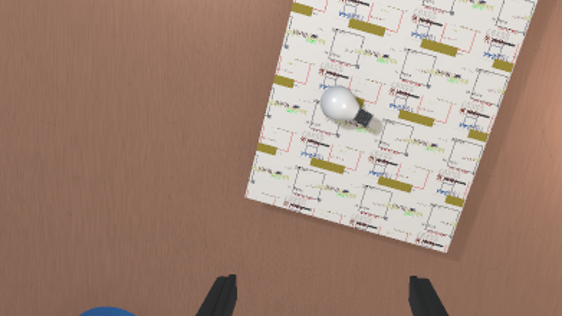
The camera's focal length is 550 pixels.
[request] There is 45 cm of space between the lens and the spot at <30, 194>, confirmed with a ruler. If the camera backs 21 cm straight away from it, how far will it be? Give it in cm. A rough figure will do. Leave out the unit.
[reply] 66
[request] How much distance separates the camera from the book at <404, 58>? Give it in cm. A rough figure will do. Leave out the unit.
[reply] 36
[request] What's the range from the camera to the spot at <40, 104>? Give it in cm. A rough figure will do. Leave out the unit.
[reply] 43
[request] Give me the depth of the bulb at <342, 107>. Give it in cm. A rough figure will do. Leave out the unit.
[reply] 35
